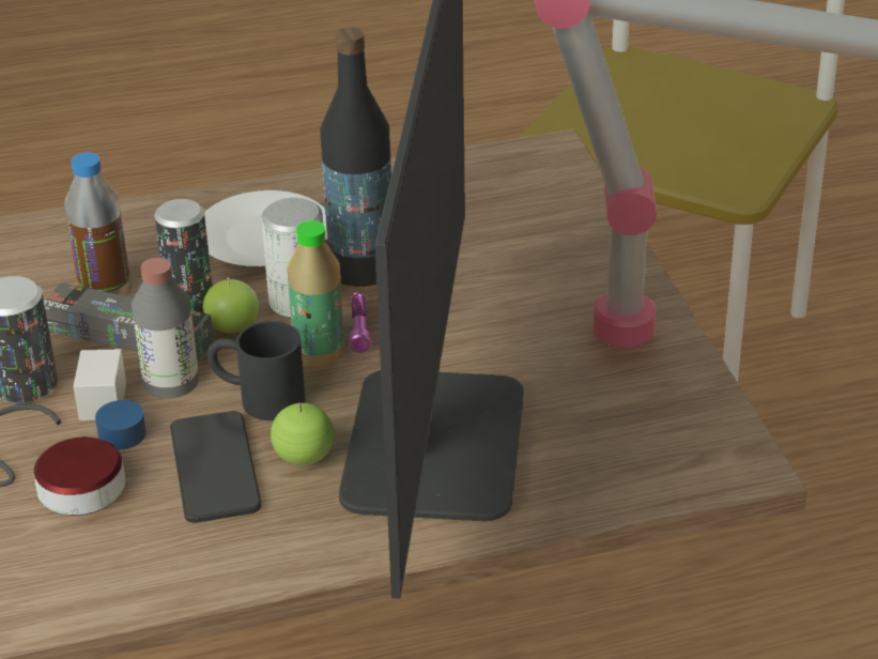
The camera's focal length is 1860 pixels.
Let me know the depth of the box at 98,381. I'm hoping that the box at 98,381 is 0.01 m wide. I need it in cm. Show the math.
True size ≈ 5.4 cm
Edge pixels: (74, 385), (125, 385)
Size in the image = 125 − 74 = 51 px
Depth = focal length × true size / size in the image = 1860 × 5.4 / 51 = 196.9 cm
